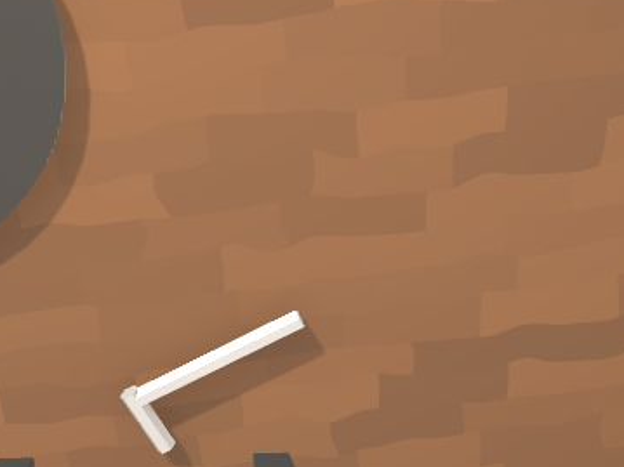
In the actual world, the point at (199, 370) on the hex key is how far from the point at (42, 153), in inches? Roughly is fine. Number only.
3
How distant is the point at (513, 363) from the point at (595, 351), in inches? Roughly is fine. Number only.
1
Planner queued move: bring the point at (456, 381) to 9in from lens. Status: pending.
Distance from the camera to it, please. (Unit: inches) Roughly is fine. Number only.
10
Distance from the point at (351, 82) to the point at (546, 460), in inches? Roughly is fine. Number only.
5
